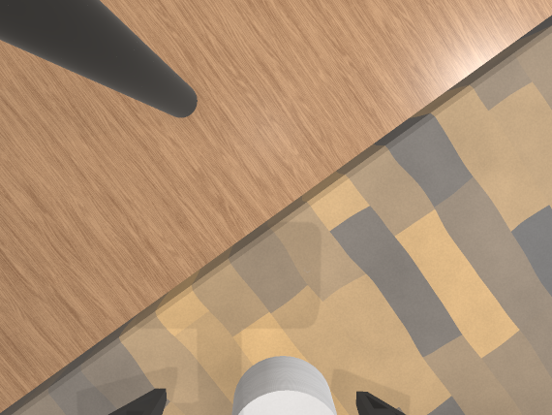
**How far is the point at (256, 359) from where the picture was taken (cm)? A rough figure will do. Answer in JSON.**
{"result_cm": 18}

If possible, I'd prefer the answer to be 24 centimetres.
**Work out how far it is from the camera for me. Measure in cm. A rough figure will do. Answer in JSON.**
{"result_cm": 18}

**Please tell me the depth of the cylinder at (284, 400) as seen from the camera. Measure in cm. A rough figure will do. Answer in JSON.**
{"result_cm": 15}

